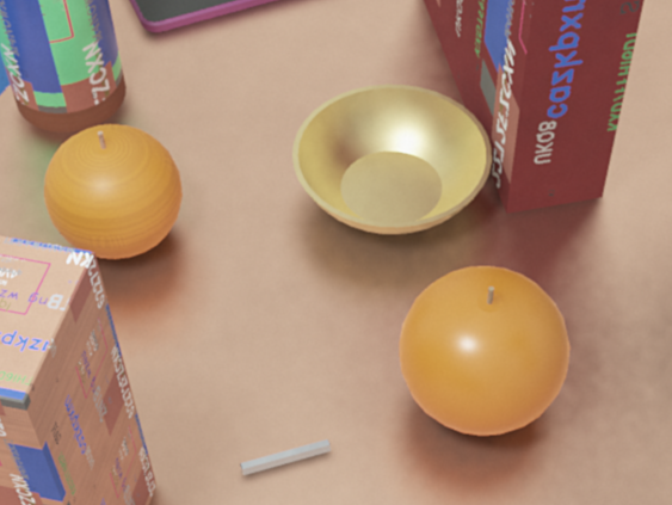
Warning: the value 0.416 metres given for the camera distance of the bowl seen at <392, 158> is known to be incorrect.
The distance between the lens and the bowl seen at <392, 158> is 0.728 metres.
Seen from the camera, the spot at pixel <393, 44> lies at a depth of 0.797 metres.
